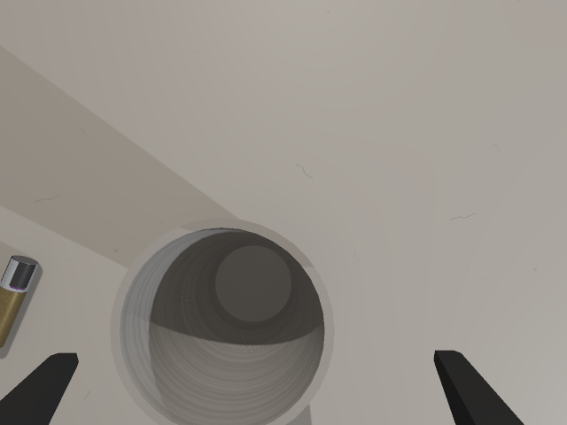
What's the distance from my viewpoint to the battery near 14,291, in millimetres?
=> 237 mm
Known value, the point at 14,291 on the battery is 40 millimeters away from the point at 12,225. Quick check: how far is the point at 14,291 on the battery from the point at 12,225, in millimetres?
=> 40 mm
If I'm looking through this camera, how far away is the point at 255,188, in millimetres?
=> 252 mm
